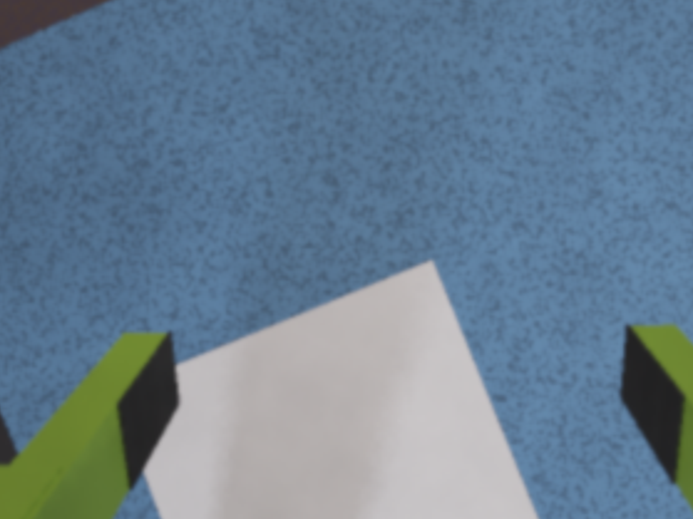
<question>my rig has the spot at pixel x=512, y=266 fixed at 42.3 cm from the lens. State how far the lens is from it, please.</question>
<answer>42.3 cm</answer>
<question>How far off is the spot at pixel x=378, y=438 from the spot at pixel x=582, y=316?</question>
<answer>16.1 cm</answer>
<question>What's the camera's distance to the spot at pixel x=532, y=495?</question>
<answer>43.3 cm</answer>
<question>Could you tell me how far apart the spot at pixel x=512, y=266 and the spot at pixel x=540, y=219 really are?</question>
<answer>3.8 cm</answer>
